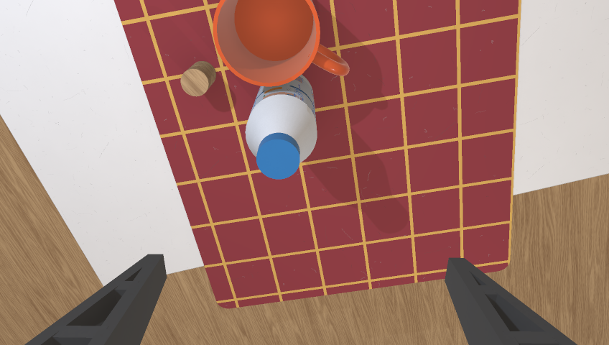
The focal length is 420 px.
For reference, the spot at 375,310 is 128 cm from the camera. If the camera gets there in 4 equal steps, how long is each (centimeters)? 32
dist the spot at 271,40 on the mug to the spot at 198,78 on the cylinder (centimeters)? 6.4
